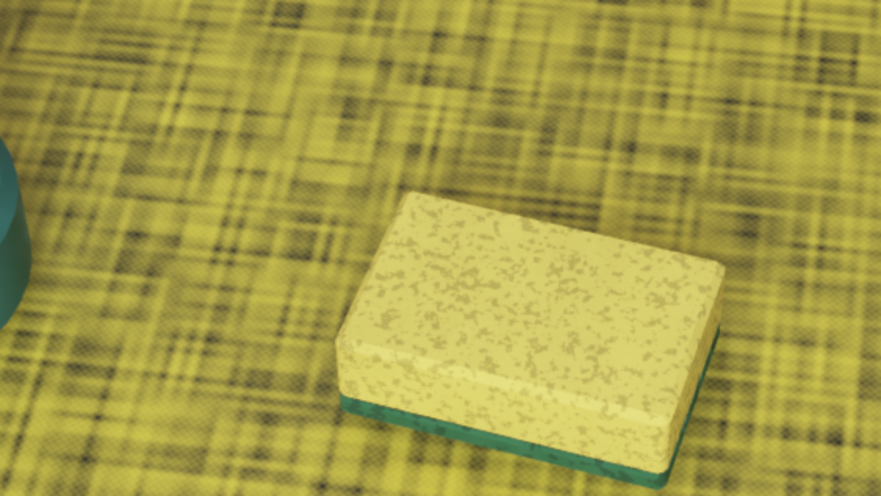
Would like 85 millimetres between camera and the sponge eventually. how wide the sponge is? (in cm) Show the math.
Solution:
Depth ≈ 70.6 cm
Edges: (499, 449), (555, 224)
Apparent span = √((555 − 499)² + (449 − 224)²) = 232 px
Focal length ≈ 2730 px
Real span = depth × apparent span / focal length = 70.6 × 232 / 2730 = 6.0 cm
